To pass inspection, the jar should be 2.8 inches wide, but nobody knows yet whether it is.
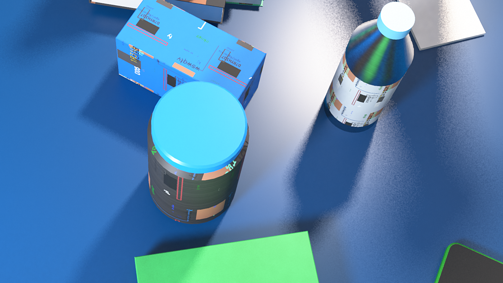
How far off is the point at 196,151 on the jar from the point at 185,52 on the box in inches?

5.9 inches

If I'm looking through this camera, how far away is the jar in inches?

25.6 inches

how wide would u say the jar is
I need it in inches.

3.3 inches

